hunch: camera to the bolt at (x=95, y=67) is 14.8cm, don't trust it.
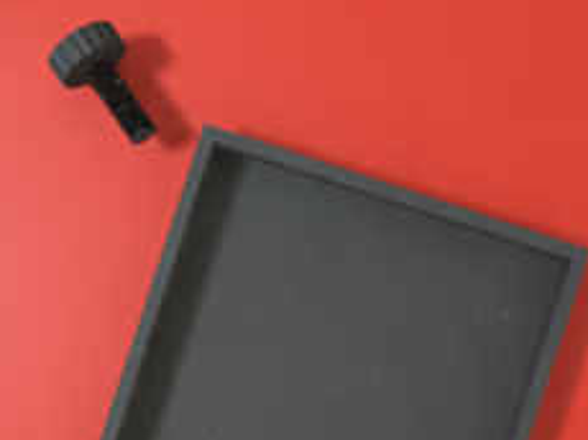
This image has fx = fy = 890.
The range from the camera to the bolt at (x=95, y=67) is 45.7cm.
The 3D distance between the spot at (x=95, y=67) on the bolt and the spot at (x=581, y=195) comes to 25.9cm.
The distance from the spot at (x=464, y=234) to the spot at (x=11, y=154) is 24.3cm.
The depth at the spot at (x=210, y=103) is 47.9cm.
